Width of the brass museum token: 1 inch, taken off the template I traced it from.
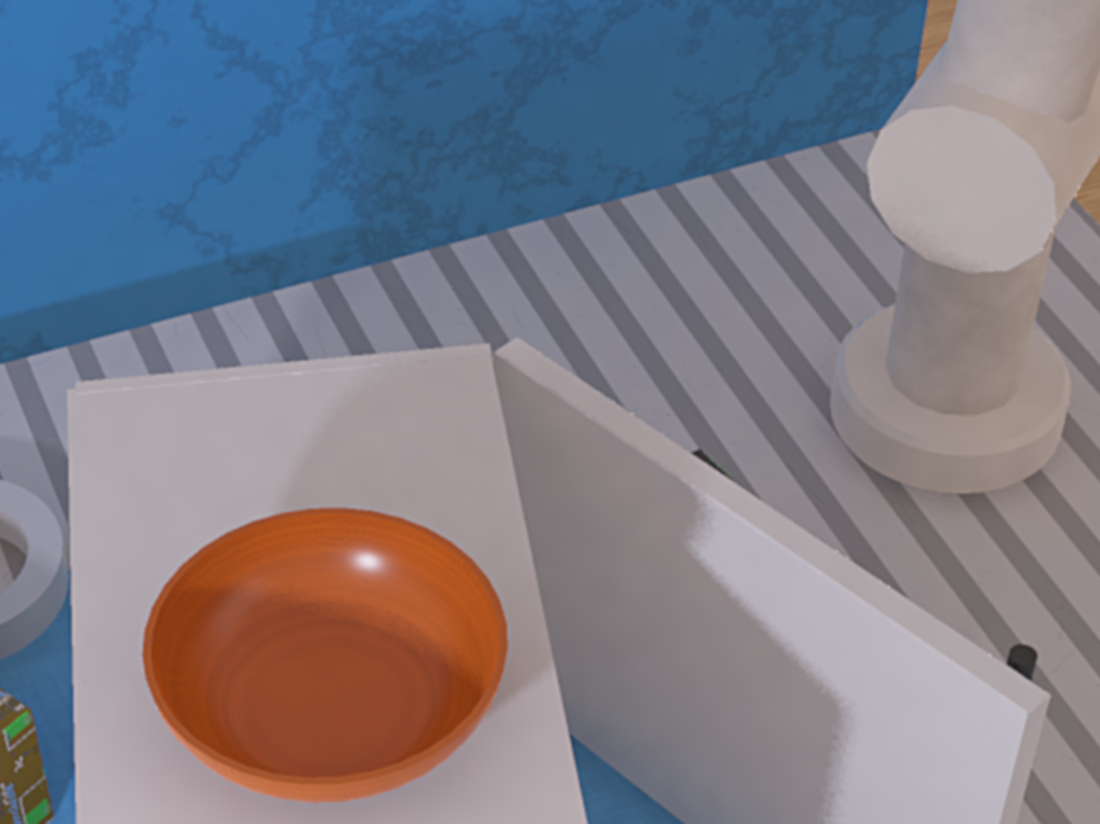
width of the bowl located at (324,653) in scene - 5 inches
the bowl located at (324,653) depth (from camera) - 34.5 inches
